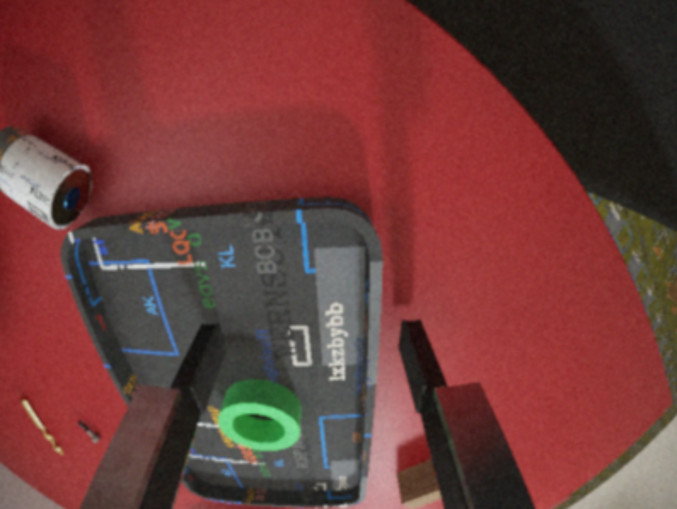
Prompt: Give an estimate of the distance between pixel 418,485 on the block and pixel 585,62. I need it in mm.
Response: 581mm

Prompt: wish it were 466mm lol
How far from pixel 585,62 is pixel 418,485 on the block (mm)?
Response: 581mm

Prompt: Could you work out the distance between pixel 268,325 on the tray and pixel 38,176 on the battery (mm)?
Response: 134mm

